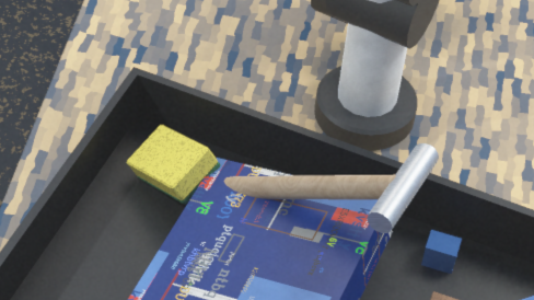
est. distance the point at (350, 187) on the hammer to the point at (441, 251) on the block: 0.16 m
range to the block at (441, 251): 1.52 m
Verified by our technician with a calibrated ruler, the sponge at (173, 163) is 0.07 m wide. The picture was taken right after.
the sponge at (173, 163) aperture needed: 0.07 m
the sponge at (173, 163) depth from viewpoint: 1.62 m
